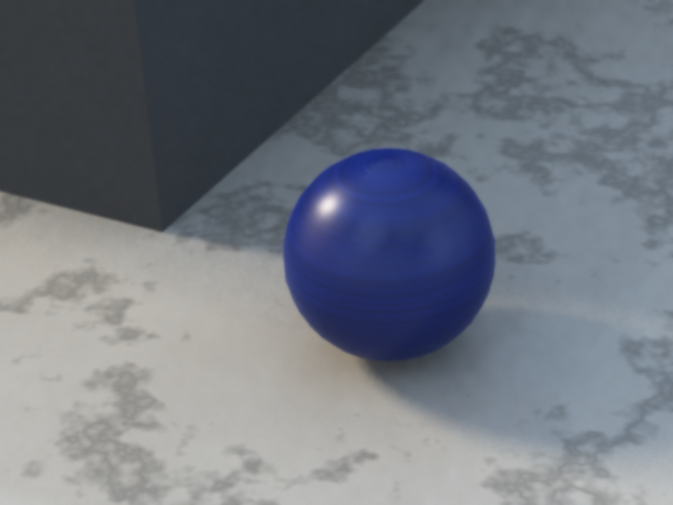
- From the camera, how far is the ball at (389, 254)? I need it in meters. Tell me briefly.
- Looks like 0.318 metres.
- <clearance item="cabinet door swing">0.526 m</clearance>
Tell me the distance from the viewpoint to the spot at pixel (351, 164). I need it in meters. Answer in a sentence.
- The camera is 0.331 metres from the spot at pixel (351, 164).
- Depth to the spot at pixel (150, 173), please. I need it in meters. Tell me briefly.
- Somewhere near 0.385 metres.
